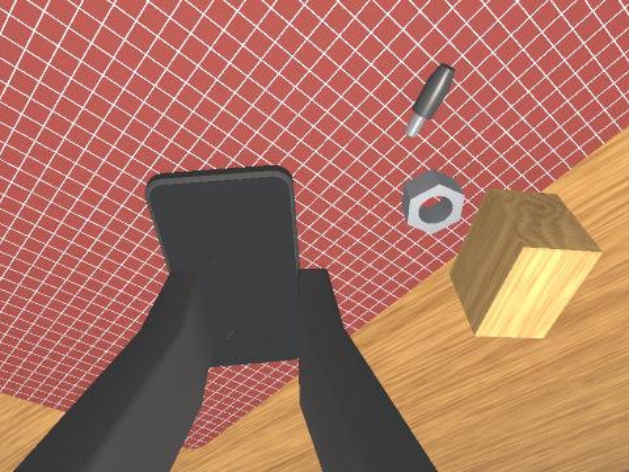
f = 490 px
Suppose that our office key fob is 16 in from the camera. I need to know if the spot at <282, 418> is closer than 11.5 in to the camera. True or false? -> False
